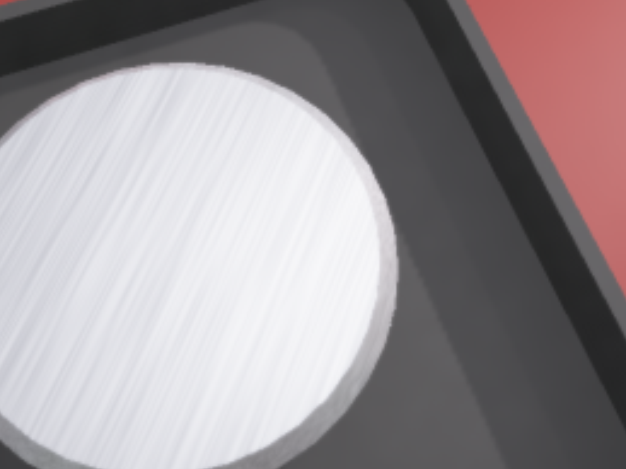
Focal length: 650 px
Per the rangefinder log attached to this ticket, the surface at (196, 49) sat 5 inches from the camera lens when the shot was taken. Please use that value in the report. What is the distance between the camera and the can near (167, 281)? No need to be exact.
Roughly 3 inches

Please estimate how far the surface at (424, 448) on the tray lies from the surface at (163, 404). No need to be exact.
Roughly 2 inches

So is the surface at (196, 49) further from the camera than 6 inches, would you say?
Nope

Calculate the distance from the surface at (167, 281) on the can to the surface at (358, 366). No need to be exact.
Roughly 1 inch

